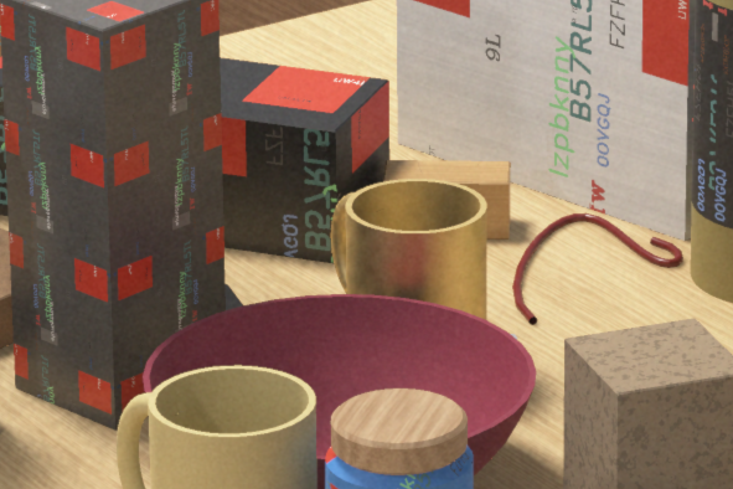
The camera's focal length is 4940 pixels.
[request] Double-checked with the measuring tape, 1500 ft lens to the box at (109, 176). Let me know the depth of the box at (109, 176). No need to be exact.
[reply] I think there's been a mix-up: it looks like 7 ft, not 1500 ft.
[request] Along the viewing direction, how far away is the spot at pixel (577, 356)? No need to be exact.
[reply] 7 ft
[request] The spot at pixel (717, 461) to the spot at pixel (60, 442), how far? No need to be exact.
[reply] 1 ft
